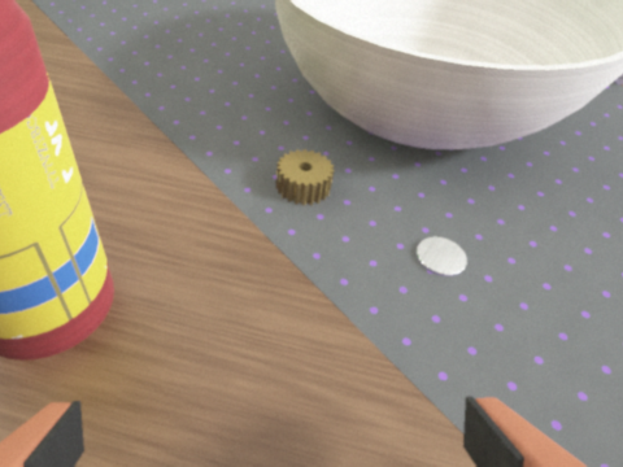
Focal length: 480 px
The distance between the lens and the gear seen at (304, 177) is 22.8 cm.
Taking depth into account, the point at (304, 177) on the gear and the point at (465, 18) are 18.9 cm apart.
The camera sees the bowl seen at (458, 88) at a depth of 19.7 cm.
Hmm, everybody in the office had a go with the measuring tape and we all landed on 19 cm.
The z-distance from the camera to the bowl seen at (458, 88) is 19 cm.
